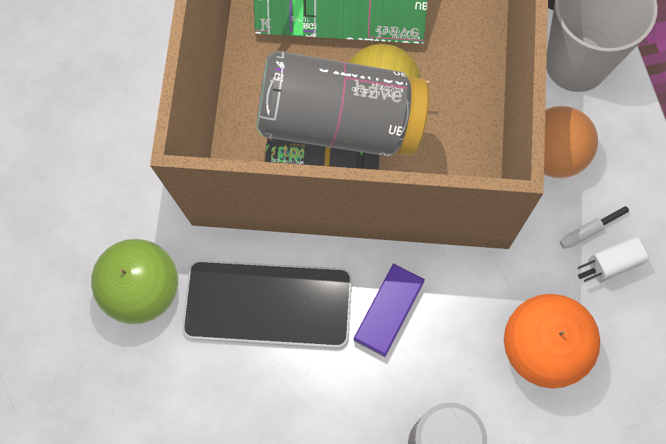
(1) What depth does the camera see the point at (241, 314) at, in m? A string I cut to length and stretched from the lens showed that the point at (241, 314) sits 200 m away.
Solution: 200 m can't be right. It looks like about 0.812 m.
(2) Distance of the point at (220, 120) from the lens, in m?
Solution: 0.871 m
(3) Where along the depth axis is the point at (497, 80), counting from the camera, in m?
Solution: 0.872 m
